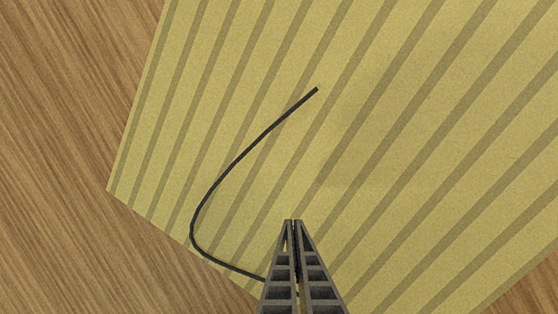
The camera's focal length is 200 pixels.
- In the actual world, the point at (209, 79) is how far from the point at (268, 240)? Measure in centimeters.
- 12.7 centimeters.
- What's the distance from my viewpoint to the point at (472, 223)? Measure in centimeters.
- 12 centimeters.
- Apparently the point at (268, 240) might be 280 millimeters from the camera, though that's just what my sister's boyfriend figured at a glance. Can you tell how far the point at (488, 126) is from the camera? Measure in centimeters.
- 11 centimeters.
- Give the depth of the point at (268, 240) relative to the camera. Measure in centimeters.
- 15.4 centimeters.
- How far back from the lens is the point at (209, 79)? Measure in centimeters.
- 14.3 centimeters.
